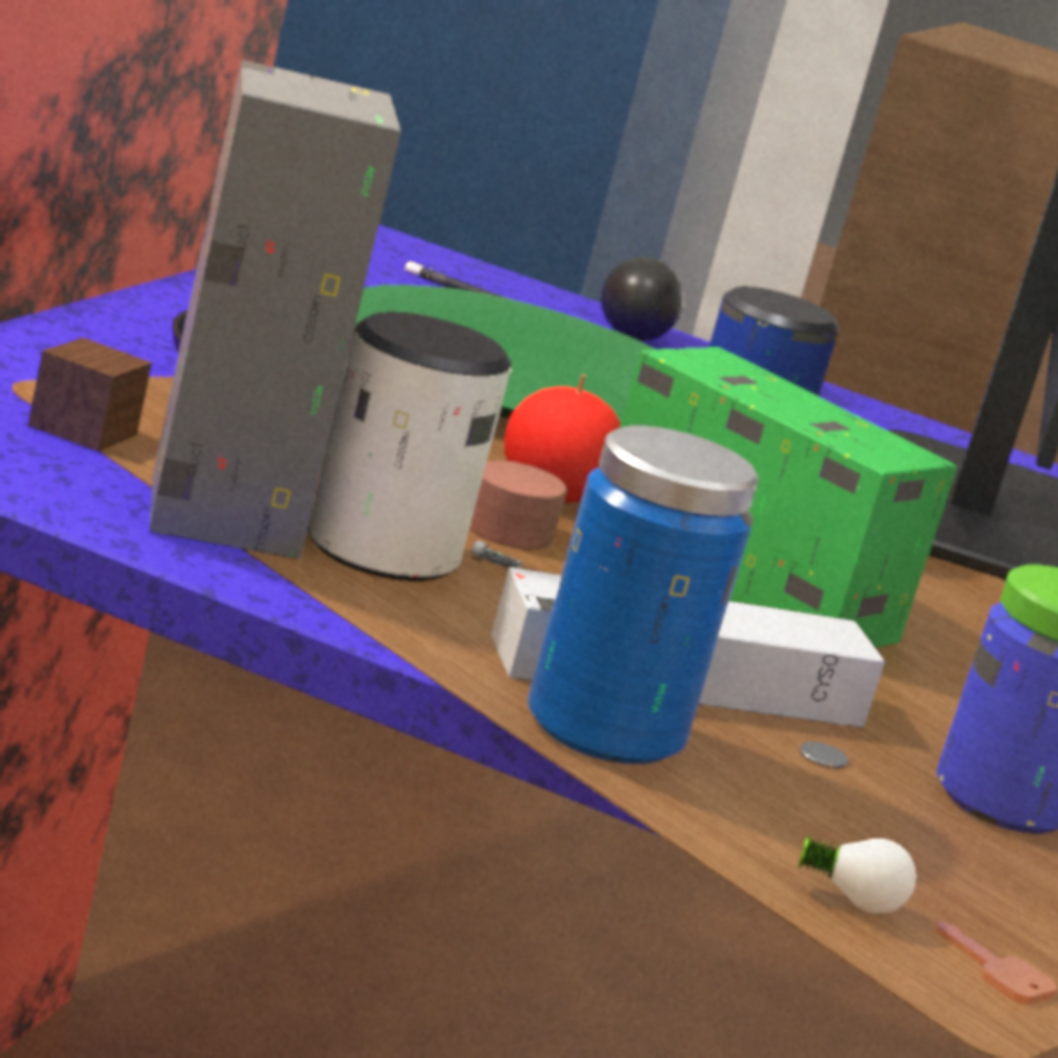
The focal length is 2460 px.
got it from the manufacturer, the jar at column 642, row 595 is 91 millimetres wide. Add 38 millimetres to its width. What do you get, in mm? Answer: 129 millimetres
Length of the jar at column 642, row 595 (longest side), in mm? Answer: Approximately 185 millimetres
